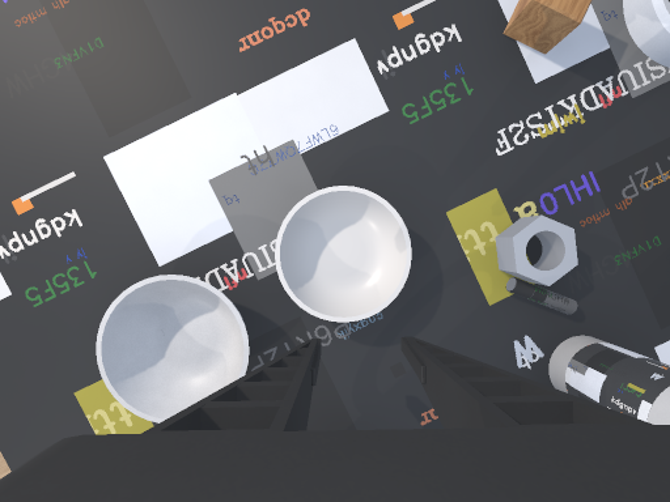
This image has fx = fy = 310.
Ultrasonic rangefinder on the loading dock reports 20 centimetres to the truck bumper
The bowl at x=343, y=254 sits 20.4 centimetres from the camera.
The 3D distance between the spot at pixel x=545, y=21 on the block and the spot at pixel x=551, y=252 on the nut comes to 14.1 centimetres.
